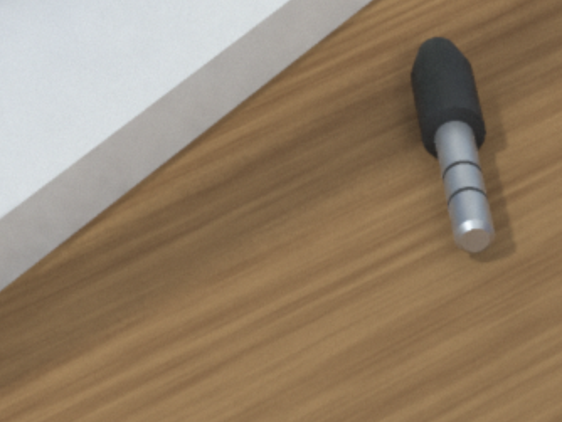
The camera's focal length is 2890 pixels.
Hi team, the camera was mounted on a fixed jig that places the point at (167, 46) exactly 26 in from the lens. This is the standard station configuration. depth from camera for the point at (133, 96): Approximately 25.3 in.
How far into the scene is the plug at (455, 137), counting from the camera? Approximately 24.9 in.
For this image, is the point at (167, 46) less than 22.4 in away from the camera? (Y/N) N.
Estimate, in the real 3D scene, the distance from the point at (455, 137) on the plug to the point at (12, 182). Approximately 3.8 in.
